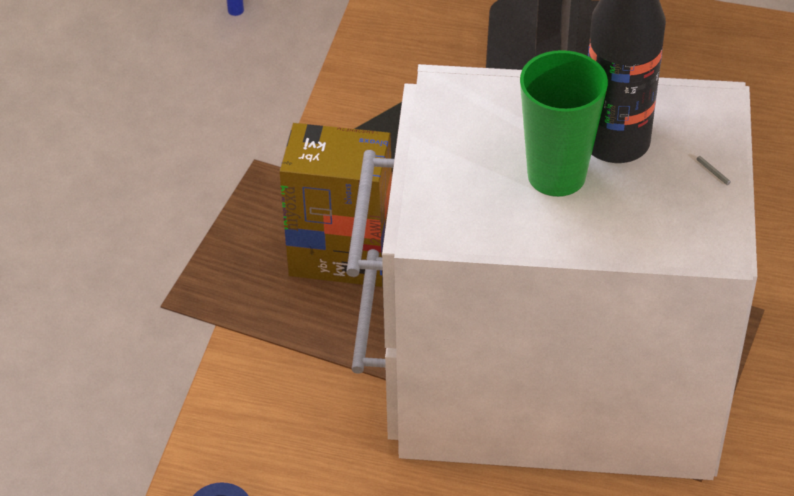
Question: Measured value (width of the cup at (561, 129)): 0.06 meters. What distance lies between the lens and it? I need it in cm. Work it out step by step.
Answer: Real size ≈ 6.0 cm (from the question)
Edges: (522, 114), (596, 131)
Size in the image = √((596 - 522)² + (131 - 114)²) = 76 px
Focal length ≈ 1880 px
Distance from the camera = focal length · real size / size in the image = 1880 · 6.0 / 76 = 148.4 cm
